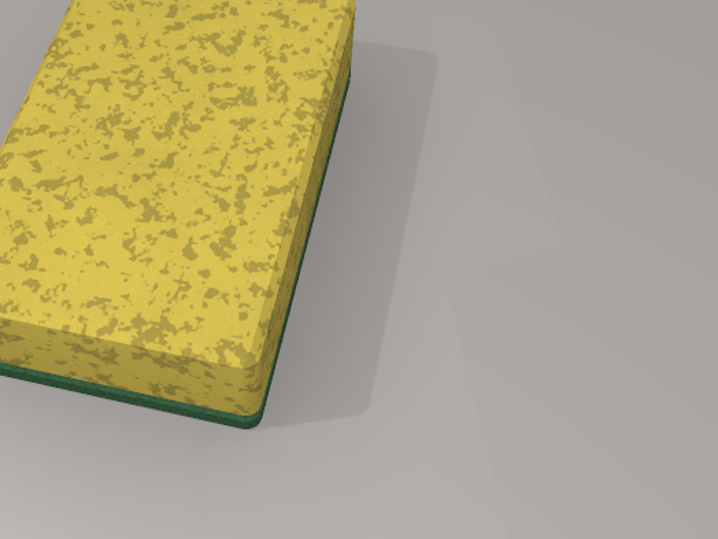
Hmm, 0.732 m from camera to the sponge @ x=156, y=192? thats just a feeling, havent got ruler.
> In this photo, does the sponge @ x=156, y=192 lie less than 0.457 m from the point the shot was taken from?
yes
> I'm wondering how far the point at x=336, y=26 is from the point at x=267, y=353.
0.09 m
